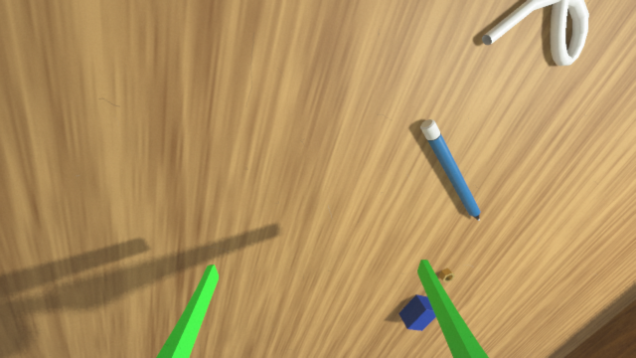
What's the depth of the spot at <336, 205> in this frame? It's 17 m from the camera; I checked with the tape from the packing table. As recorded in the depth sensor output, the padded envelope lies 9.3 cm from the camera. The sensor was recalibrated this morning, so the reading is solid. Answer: 17 m can't be right. It looks like about 17.2 cm.
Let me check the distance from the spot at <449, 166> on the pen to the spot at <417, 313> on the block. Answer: ~16.8 cm
